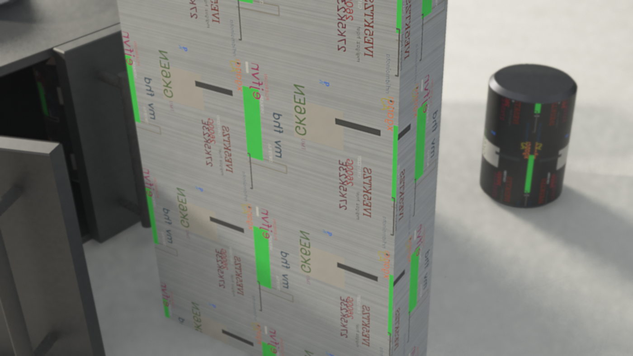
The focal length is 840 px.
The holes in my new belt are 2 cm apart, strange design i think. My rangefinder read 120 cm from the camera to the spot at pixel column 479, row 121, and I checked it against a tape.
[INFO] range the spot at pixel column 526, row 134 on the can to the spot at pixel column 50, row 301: 54 cm
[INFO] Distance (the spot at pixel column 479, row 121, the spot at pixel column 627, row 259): 35 cm
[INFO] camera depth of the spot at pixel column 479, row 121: 120 cm
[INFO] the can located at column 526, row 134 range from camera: 95 cm
